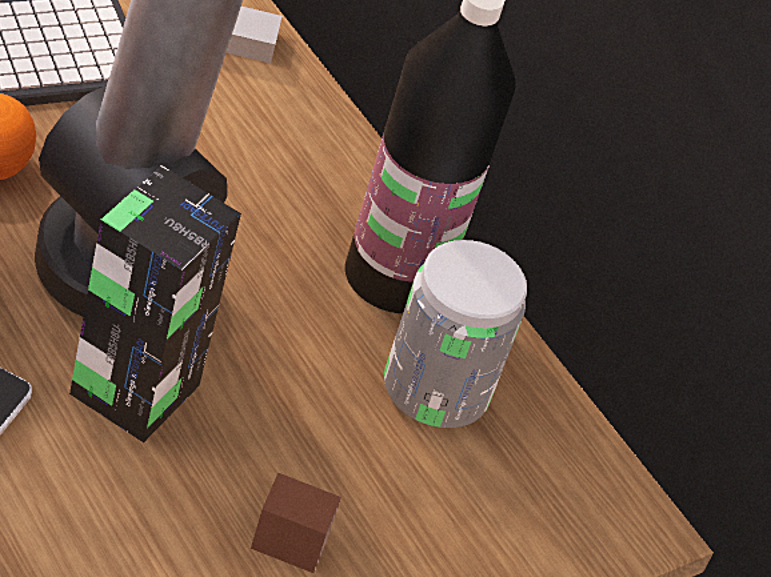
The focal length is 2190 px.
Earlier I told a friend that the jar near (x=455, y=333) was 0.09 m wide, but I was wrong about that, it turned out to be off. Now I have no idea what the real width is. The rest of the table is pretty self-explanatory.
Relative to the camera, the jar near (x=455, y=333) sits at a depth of 1.66 m.
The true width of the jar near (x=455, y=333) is 0.08 m.
